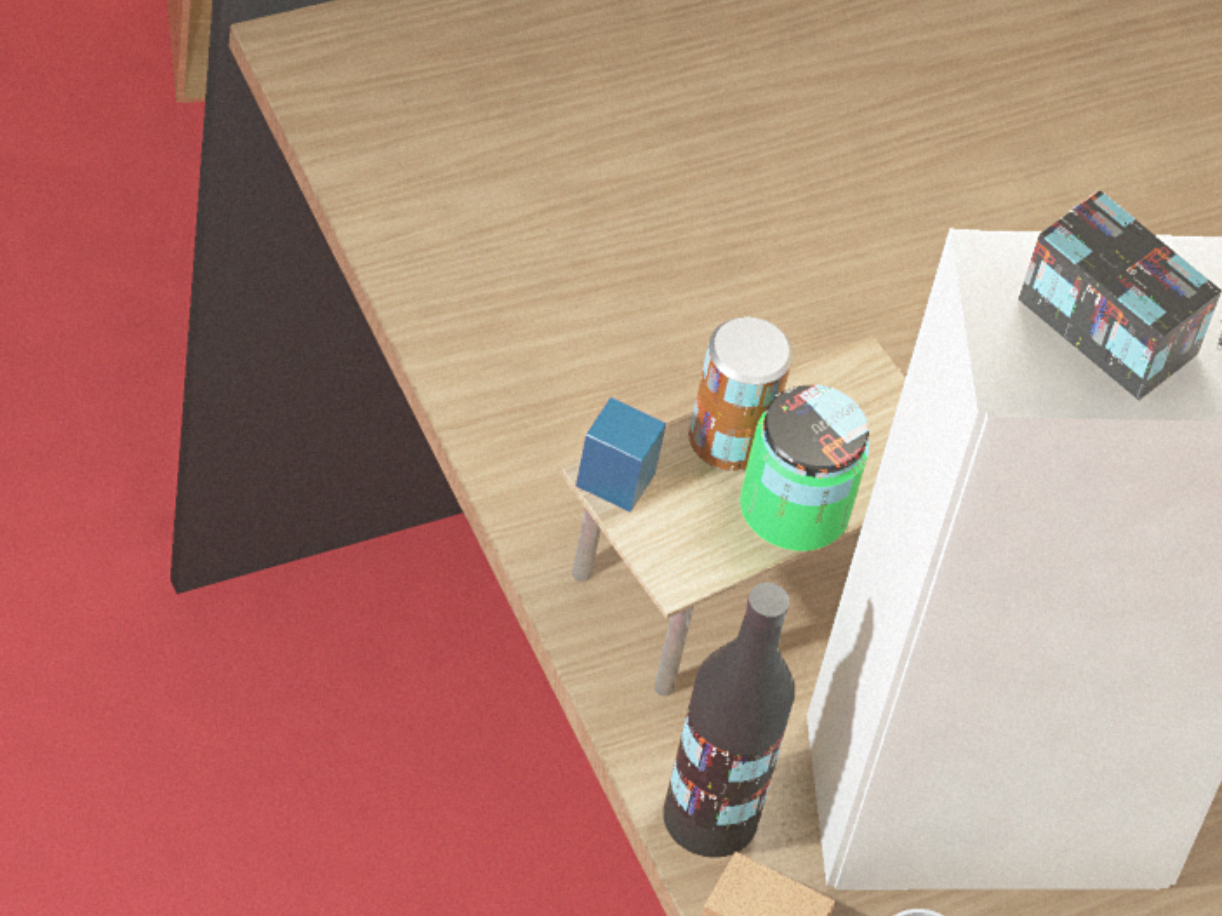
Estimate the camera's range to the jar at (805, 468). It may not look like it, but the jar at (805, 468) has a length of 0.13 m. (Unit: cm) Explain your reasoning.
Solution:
Physical size = 13.0 cm (as stated)
Edge pixels: (782, 545), (828, 389)
Size in the image = sqrt((828 - 782)**2 + (545 - 389)**2) = 163 px
Focal length ~ 4280 px
Distance from the camera = focal length * physical size / size in the image = 4280 * 13.0 / 163 = 341.3 cm
